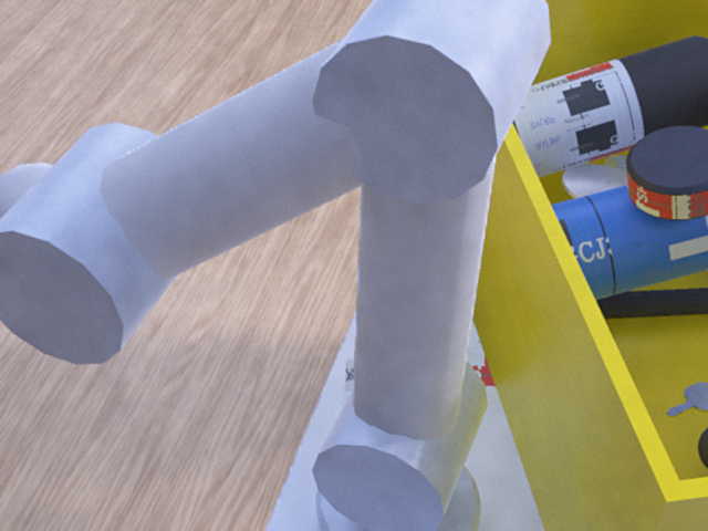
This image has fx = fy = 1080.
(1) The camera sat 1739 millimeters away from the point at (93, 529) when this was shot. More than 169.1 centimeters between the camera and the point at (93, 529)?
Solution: Yep
